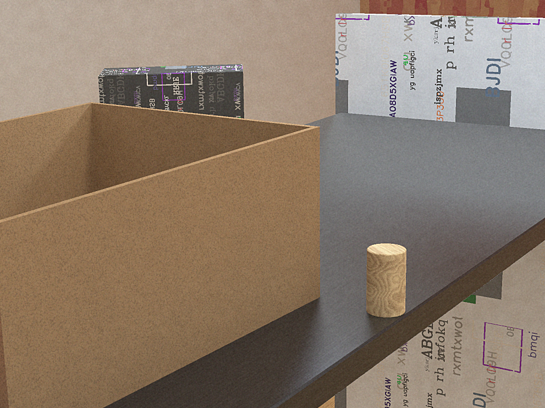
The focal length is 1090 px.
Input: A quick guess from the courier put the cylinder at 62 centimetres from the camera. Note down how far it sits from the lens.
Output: Approx. 100.1 centimetres.
